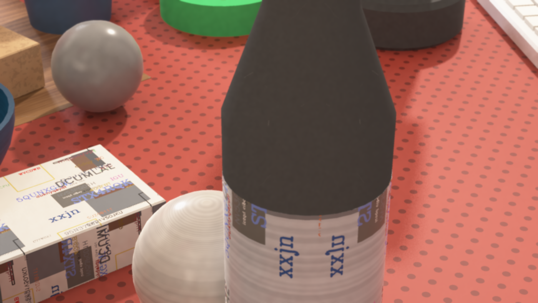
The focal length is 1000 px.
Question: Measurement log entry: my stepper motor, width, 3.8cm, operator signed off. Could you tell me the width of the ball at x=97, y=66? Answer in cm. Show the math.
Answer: Depth ≈ 60.7 cm
Endpoints: (59, 91), (135, 40)
Span in the image = √((135 − 59)² + (91 − 40)²) = 92 px
Real span = depth × span in the image ÷ focal length = 60.7 × 92 ÷ 1000 = 5.6 cm
